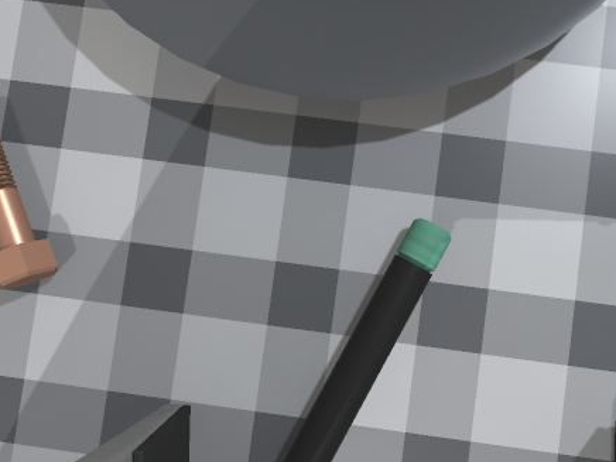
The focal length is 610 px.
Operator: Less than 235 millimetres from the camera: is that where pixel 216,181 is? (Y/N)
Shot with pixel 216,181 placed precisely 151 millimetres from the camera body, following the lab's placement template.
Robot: Y
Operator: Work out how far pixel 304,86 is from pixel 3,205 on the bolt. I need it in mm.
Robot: approx. 75 millimetres
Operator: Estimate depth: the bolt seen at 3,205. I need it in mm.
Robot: approx. 146 millimetres
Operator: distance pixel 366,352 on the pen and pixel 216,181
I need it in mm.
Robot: approx. 55 millimetres
